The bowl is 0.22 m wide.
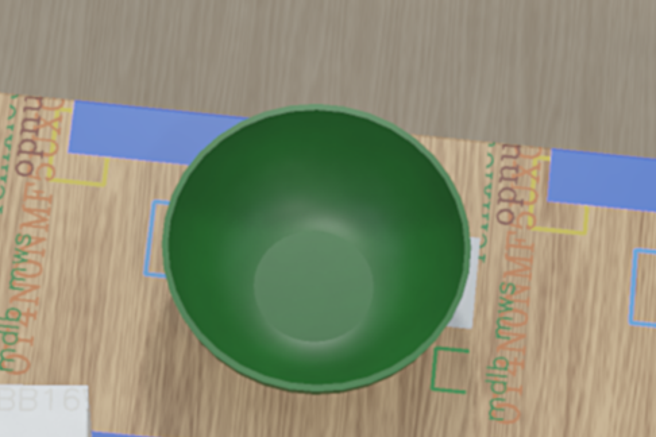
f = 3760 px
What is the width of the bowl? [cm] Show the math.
Physical size ≈ 22.0 cm (given)
Answer: 22.0 cm
